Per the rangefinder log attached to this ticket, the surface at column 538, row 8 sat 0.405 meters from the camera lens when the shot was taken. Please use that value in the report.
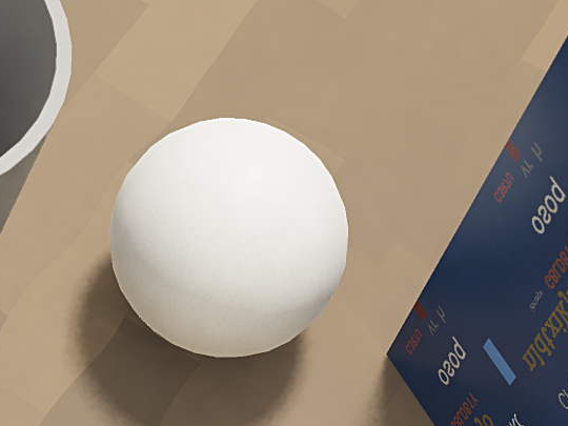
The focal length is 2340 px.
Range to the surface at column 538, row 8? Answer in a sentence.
Along the camera's viewing axis, the surface at column 538, row 8 is 0.405 meters out.
